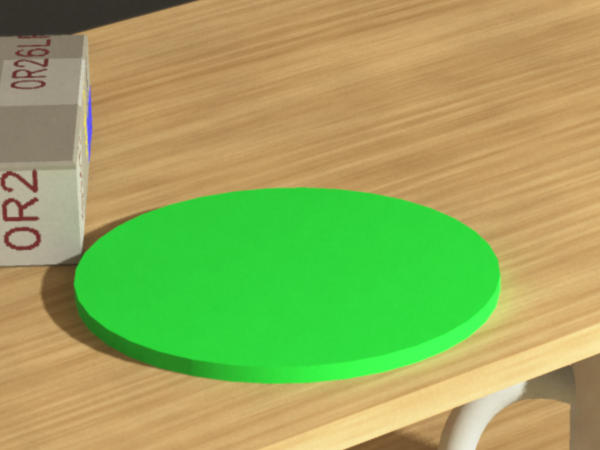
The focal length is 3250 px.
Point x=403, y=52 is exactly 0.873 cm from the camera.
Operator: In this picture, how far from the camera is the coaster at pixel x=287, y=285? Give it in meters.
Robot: 0.731 metres
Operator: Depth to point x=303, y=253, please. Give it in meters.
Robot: 0.746 metres
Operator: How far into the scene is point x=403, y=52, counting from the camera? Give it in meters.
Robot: That 0.873 cm doesn't fit this picture. I'd estimate 0.873 metres.
